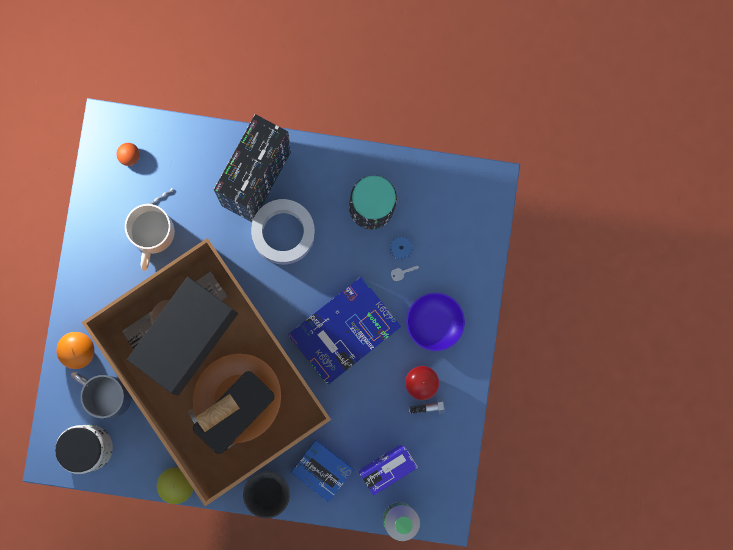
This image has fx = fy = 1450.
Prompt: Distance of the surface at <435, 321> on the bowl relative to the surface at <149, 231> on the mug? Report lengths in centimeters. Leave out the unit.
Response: 55

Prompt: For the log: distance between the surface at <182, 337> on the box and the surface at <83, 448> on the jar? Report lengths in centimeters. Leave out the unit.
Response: 26

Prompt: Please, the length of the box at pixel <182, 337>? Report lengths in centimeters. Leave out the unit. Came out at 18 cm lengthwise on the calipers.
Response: 18

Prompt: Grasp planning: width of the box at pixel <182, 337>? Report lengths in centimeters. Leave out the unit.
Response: 11

